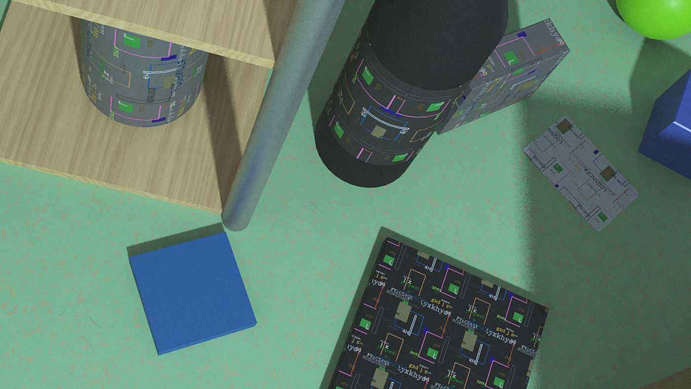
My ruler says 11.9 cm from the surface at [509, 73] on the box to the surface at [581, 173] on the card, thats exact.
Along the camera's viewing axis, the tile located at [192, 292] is 65.5 cm out.
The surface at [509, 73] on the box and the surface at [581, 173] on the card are 11.9 cm apart.
